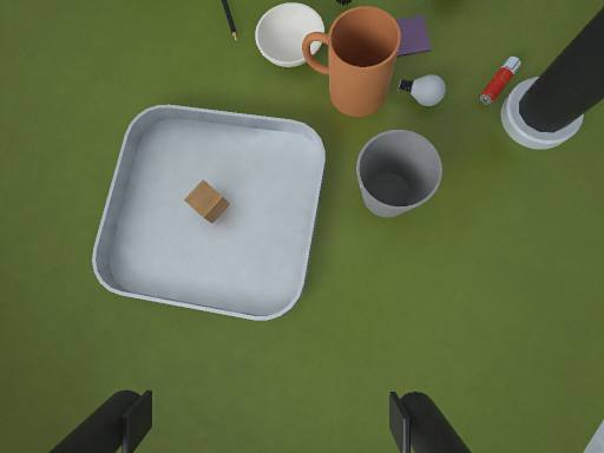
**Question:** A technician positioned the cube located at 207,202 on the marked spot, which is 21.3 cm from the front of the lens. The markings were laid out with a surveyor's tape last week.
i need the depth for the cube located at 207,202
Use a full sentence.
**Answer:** The depth of the cube located at 207,202 is 21.3 cm.

